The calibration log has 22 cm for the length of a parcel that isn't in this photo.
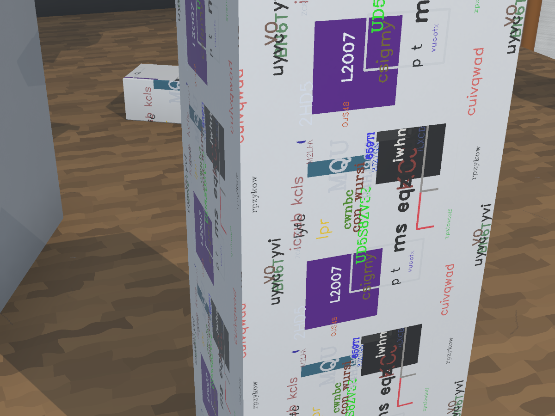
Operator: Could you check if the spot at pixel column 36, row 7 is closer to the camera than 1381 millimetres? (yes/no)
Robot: Yes.
